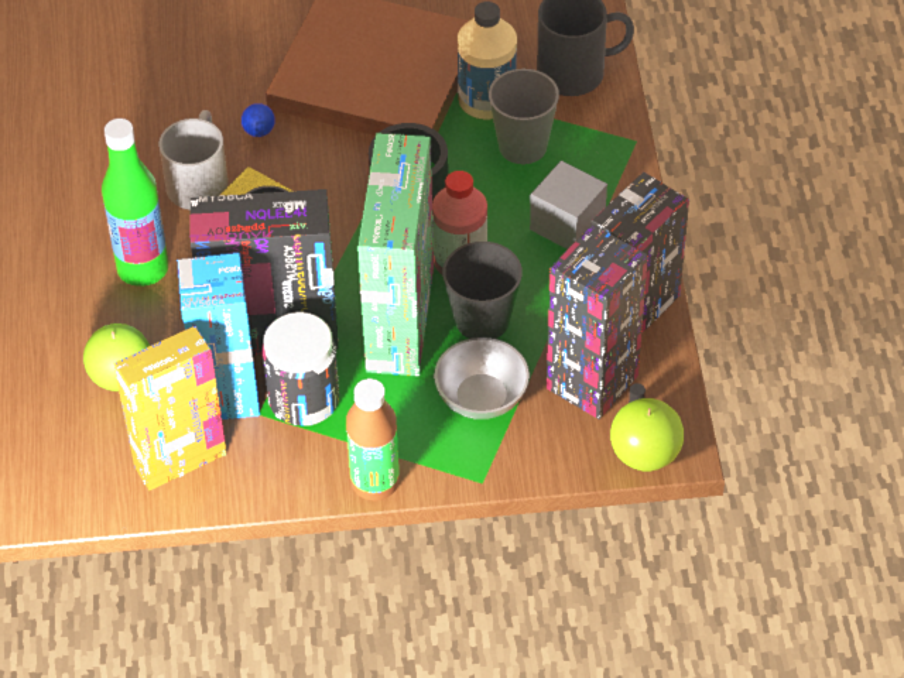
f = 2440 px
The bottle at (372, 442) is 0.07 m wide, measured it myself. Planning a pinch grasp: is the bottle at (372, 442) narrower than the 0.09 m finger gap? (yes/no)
yes

